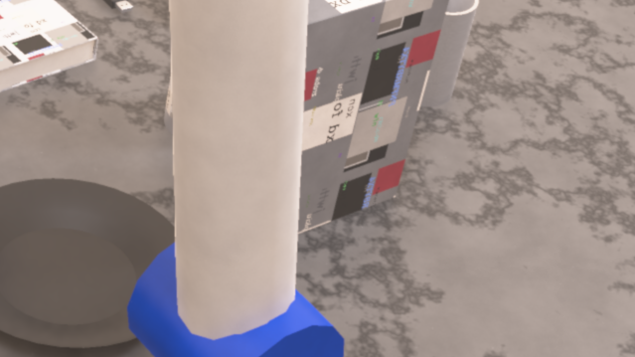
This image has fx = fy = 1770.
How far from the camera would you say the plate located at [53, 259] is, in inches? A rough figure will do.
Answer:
The scene depth at the plate located at [53, 259] is 54 in.
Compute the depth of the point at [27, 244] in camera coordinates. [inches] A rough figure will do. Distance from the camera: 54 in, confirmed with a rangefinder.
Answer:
In camera coordinates, the point at [27, 244] has a depth of 54 in.
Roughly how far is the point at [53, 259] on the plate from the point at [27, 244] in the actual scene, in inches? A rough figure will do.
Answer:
Measured point to point, the point at [53, 259] on the plate and the point at [27, 244] are 1 in apart.
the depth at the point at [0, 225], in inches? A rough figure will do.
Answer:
The point at [0, 225] is at a depth of 54 in.
